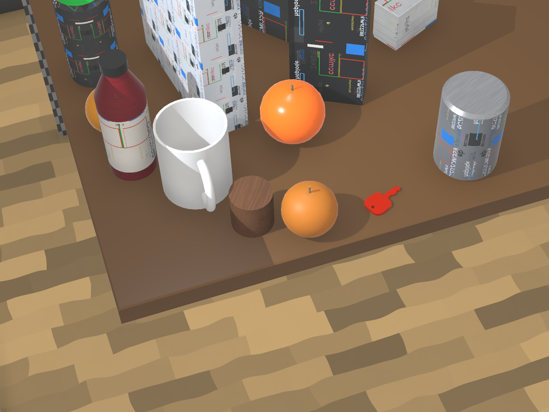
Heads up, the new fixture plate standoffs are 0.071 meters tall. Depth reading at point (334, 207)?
1.126 meters
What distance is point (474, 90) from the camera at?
1.135 meters
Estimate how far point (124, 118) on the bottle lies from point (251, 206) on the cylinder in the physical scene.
0.168 meters
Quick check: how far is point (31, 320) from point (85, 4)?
1.1 meters
